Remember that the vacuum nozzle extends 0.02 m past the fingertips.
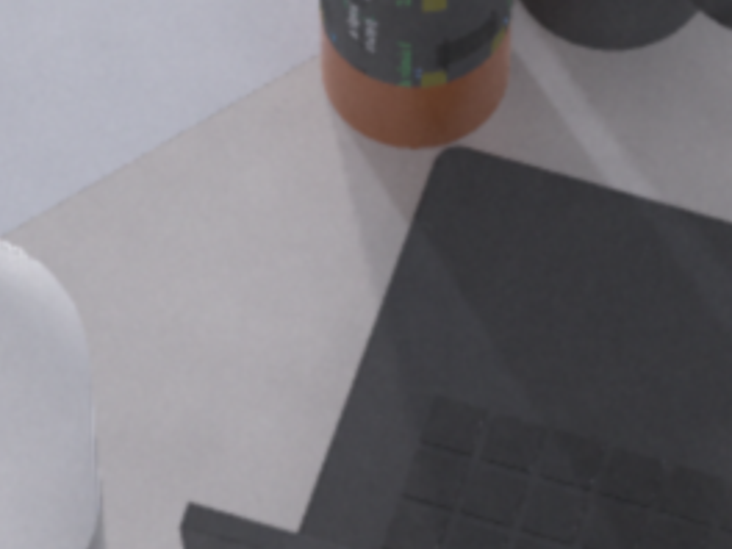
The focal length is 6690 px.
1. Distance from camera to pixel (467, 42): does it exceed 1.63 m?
yes
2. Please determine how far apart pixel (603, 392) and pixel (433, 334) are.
around 0.06 m
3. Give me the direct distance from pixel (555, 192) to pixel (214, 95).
around 0.11 m
